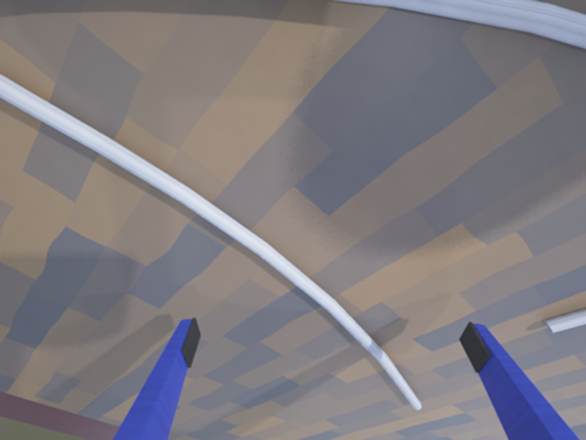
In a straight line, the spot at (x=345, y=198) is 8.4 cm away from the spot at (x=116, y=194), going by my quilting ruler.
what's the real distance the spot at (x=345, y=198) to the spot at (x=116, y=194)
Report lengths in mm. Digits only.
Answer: 84
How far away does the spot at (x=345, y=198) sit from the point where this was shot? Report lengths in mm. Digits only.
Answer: 100
